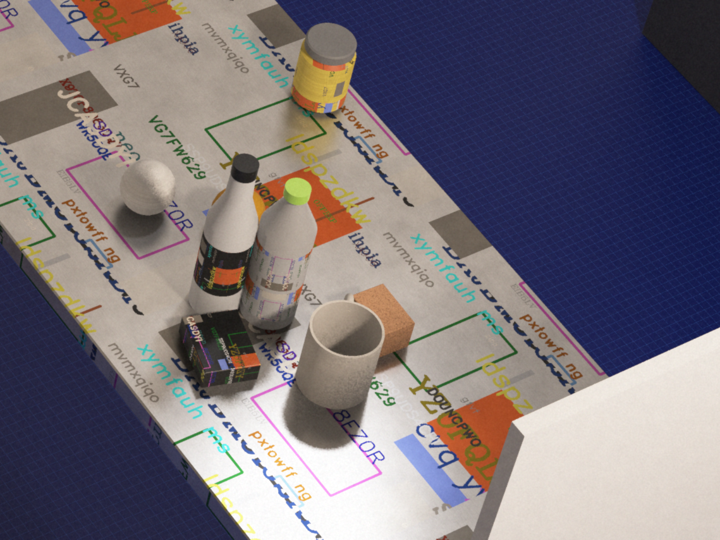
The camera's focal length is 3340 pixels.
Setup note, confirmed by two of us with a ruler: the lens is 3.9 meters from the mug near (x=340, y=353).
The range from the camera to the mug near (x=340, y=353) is 3.9 meters.
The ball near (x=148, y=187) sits 3.9 meters from the camera.
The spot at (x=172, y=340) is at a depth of 3.9 meters.
